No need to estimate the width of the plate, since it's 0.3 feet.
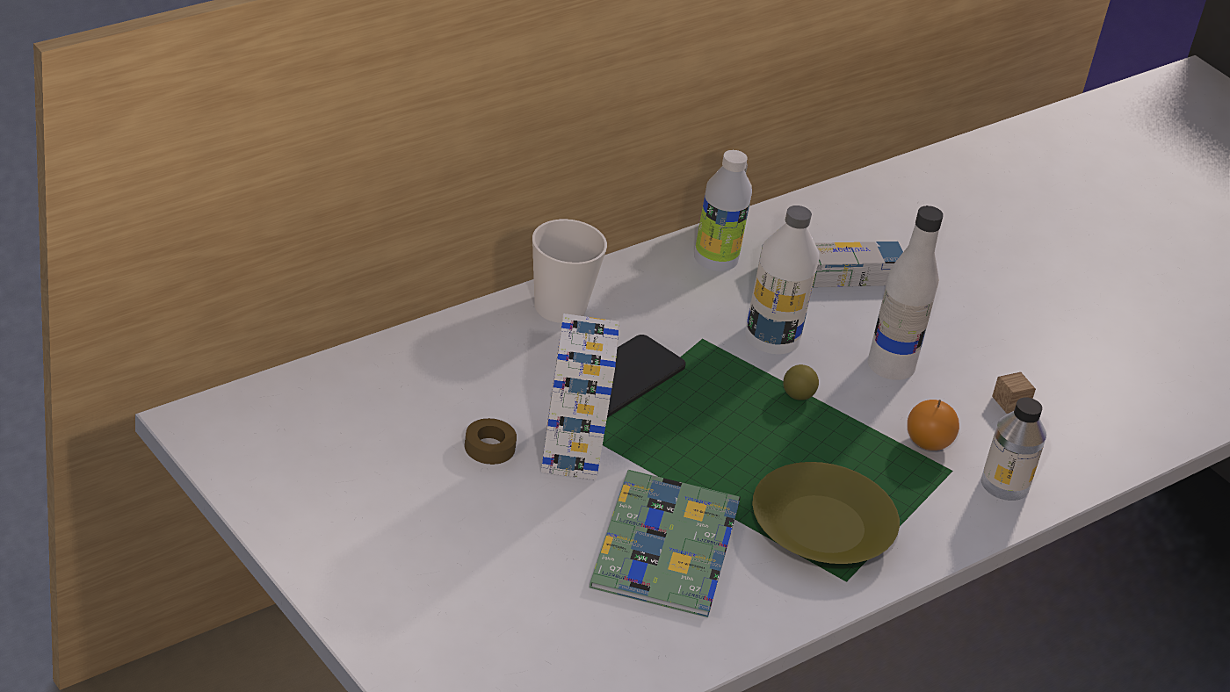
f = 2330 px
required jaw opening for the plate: 0.3 feet
